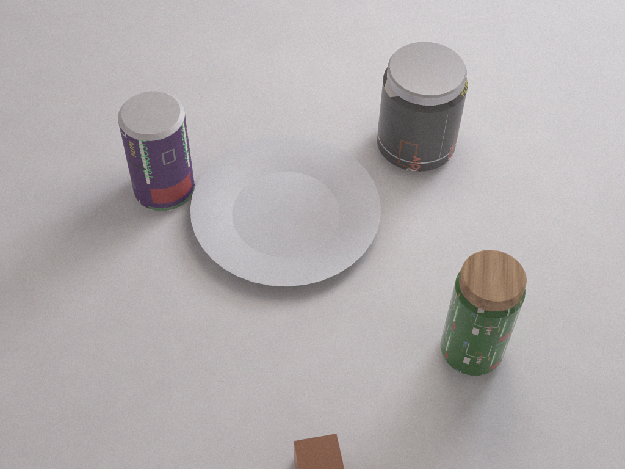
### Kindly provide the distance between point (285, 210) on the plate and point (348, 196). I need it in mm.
69 mm

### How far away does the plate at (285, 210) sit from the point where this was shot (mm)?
1026 mm

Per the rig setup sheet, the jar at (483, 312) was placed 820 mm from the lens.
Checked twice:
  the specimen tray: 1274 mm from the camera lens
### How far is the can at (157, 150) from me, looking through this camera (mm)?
937 mm

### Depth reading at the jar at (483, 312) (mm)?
820 mm

